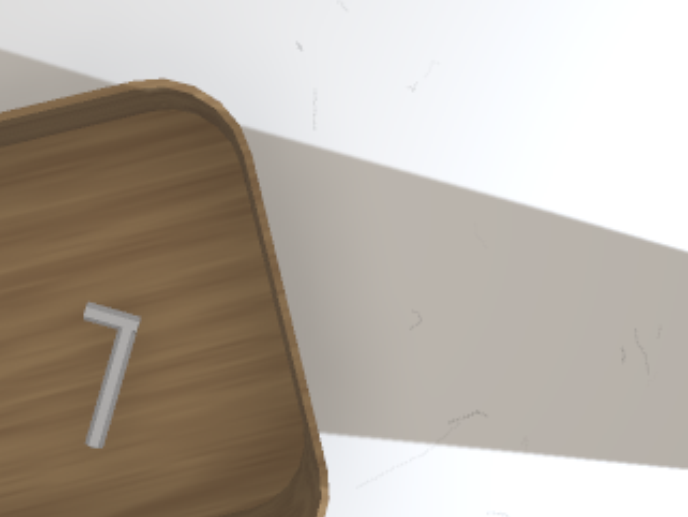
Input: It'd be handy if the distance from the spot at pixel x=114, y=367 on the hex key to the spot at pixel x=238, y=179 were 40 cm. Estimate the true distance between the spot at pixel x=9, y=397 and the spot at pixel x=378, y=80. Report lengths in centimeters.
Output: 15.9
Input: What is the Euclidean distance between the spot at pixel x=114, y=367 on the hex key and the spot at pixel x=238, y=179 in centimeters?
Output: 7.3
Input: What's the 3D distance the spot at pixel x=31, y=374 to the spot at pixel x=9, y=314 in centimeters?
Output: 2.1
